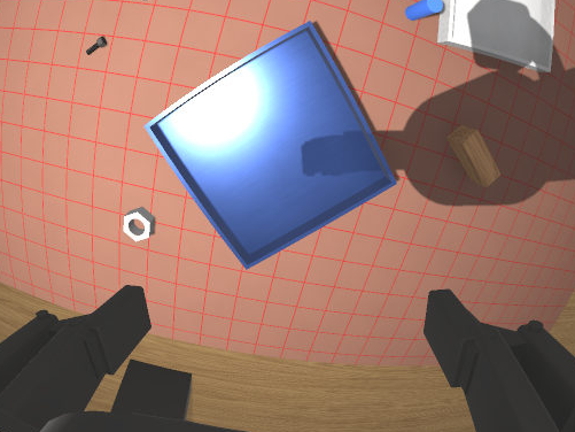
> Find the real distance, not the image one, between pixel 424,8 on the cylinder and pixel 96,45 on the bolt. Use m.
0.394
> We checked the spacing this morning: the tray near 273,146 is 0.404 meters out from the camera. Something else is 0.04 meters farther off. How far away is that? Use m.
0.444
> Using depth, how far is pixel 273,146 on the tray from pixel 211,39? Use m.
0.153
